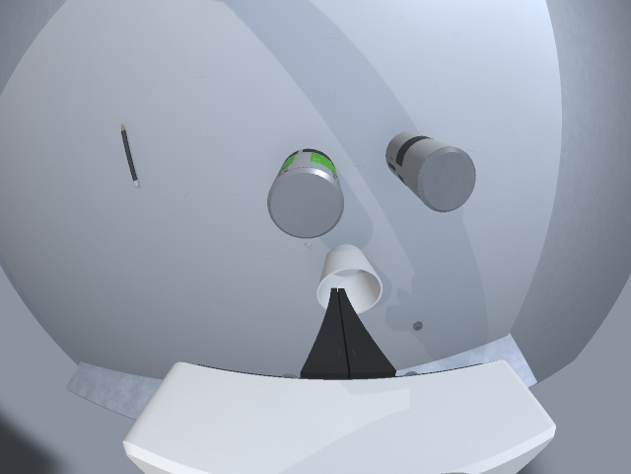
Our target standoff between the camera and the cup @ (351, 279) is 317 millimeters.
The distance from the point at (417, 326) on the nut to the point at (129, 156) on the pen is 623 millimeters.
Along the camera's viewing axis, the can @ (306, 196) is 224 millimeters out.
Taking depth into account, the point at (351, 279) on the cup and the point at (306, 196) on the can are 216 millimeters apart.
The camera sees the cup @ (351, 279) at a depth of 398 millimeters.
